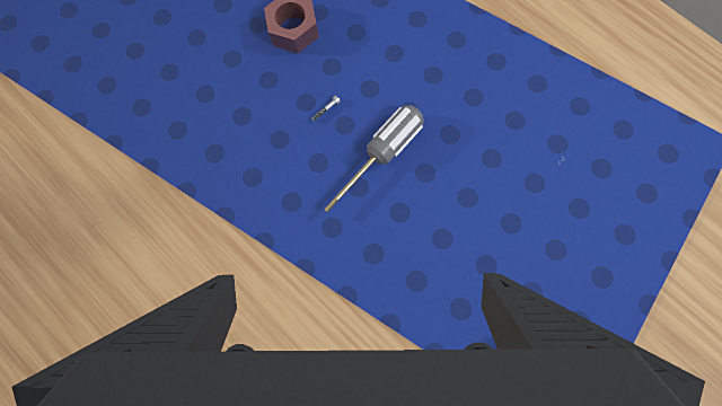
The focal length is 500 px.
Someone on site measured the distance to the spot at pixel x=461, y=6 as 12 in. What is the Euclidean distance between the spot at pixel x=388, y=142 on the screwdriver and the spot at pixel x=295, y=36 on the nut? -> 3.3 in
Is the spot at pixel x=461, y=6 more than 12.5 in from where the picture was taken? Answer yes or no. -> no
